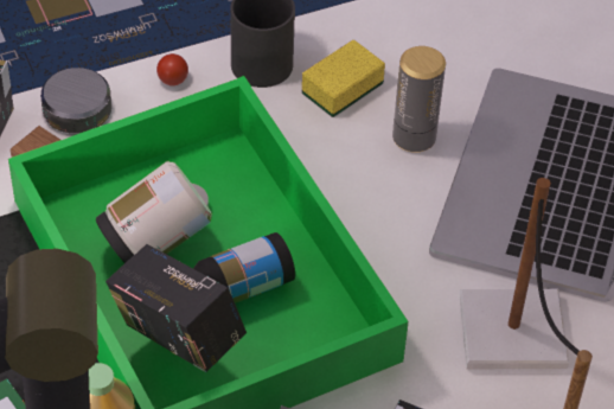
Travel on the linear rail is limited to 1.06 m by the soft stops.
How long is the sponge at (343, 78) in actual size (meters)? Approx. 0.1 m
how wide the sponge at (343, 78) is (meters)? Approx. 0.07 m
